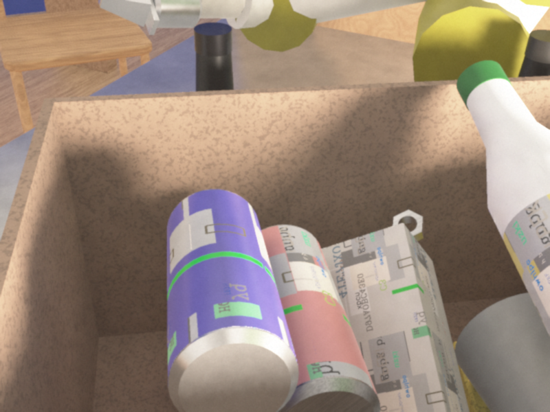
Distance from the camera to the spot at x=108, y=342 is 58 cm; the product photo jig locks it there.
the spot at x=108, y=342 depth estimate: 58 cm
